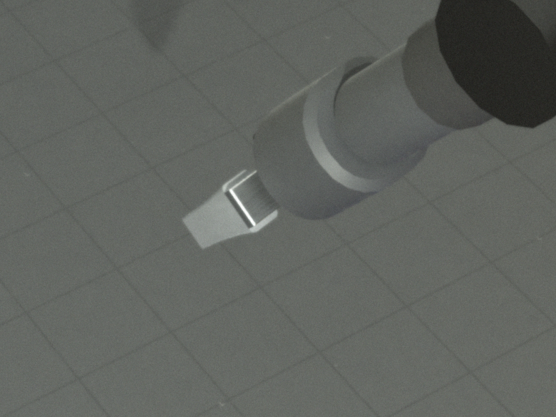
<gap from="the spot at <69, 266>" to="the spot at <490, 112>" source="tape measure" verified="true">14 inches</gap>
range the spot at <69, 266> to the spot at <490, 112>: 14 inches
